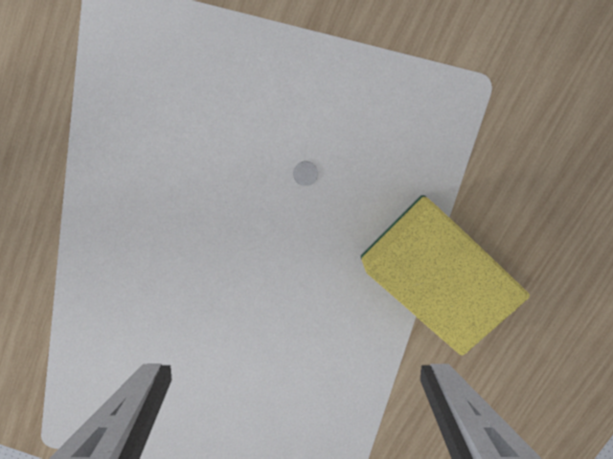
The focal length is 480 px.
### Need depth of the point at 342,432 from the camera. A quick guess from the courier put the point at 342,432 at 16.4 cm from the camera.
I'd say 42.7 cm.

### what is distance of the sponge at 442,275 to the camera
Roughly 35 cm from the viewpoint.

